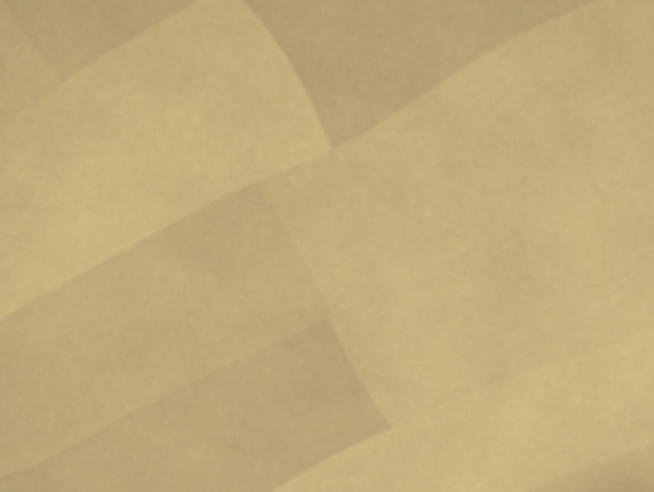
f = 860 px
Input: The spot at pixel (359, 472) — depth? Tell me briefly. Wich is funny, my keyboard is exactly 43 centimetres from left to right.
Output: Close to 21.4 centimetres.
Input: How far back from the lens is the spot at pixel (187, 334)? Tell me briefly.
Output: Around 19.9 centimetres.
